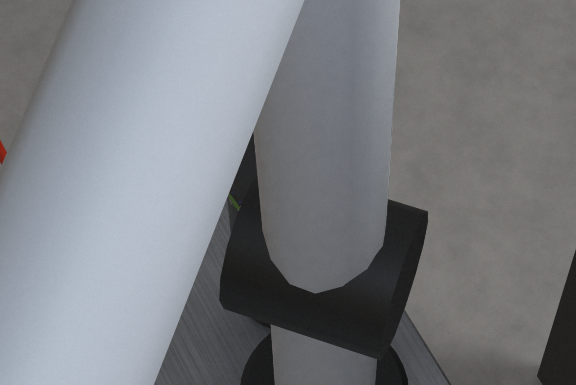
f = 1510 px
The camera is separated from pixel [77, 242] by 35.2 centimeters.
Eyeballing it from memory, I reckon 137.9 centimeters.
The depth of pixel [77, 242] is 35.2 centimeters.
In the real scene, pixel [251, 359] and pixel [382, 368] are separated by 7.4 centimeters, point to point.
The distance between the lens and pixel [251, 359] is 86.1 centimeters.
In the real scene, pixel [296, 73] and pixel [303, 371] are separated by 27 centimeters, point to point.
